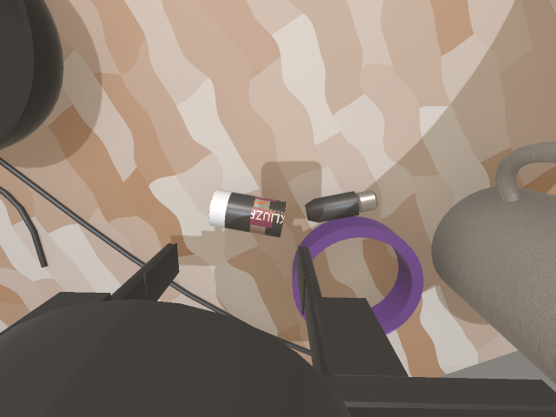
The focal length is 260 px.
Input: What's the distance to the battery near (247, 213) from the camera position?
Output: Measured from the camera, the battery near (247, 213) is 17.4 centimeters away.
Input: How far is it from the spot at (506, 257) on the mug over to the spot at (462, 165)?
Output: Going straight from the spot at (506, 257) on the mug to the spot at (462, 165) covers 7.5 centimeters.
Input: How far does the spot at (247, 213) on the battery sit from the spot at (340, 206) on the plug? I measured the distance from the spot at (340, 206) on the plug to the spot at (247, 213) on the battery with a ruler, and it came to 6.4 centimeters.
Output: The straight-line distance between the spot at (340, 206) on the plug and the spot at (247, 213) on the battery is 6.4 centimeters.
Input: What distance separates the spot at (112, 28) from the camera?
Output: Along the camera's viewing axis, the spot at (112, 28) is 17.4 centimeters out.
